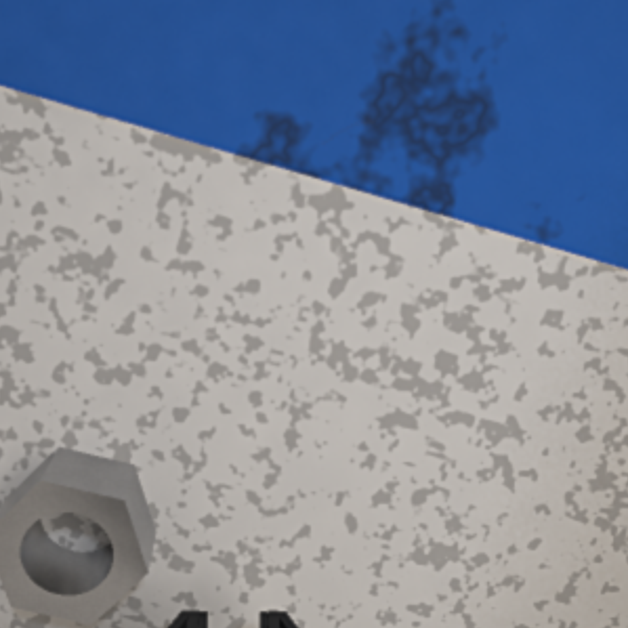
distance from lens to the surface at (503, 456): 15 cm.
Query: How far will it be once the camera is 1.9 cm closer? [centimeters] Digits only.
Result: 13.1
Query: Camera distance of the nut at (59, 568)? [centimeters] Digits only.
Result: 14
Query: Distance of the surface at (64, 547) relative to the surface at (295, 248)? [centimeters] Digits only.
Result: 7.5
